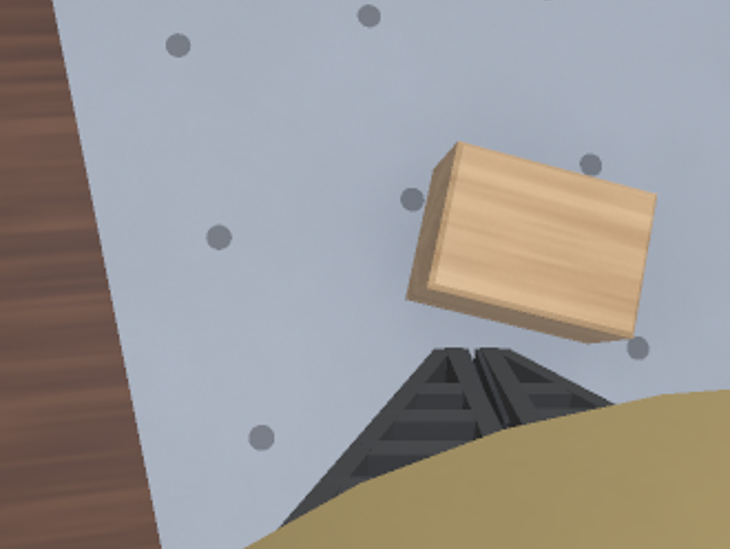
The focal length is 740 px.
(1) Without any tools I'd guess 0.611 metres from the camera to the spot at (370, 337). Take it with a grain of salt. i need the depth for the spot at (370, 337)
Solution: 0.193 metres
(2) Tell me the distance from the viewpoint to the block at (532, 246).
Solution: 0.175 metres
